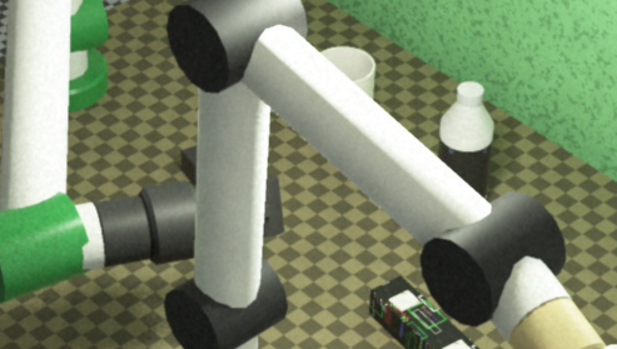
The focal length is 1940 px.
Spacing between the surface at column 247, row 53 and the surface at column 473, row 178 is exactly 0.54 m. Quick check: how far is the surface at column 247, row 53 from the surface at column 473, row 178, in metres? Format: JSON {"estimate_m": 0.54}
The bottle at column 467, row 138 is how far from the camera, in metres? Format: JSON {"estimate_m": 1.77}
